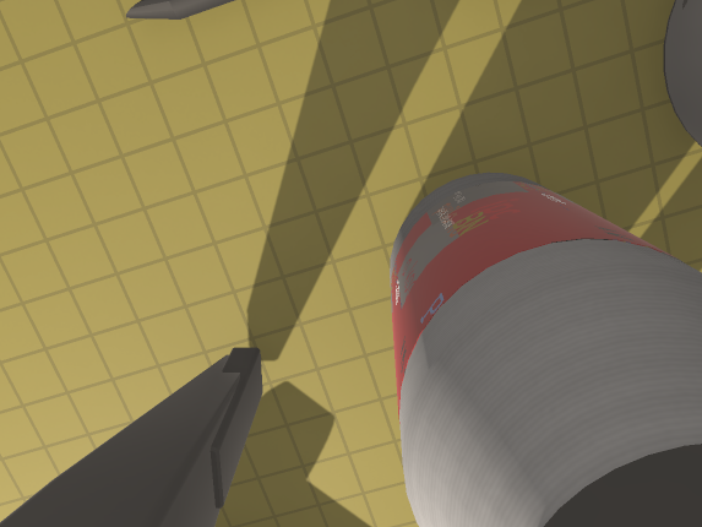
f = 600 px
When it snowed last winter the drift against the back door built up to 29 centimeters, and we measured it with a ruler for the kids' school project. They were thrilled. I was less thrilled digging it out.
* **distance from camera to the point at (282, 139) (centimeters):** 13
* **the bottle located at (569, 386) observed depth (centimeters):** 5
